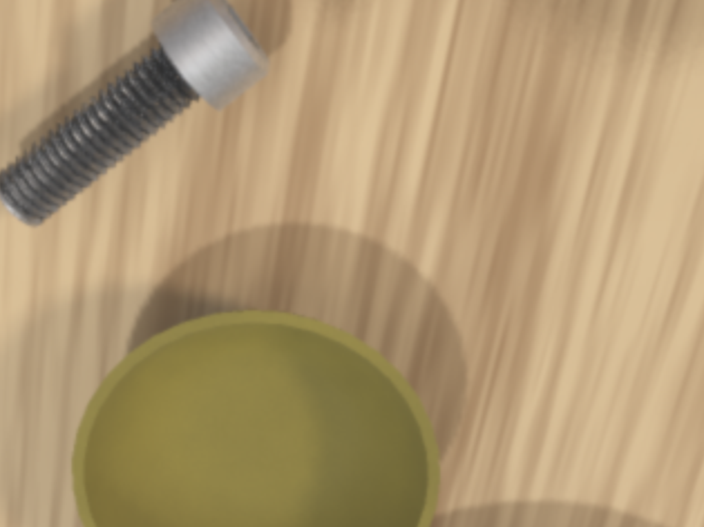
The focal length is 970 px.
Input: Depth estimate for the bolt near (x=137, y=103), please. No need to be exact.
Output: 9 inches.
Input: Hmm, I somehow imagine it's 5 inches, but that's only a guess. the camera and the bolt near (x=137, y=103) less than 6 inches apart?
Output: Nope.
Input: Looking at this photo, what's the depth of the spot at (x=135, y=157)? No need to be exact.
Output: 10 inches.
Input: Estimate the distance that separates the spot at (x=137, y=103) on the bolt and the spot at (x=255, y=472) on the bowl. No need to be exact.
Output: 4 inches.
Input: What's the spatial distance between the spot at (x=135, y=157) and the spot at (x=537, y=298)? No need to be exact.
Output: 4 inches.
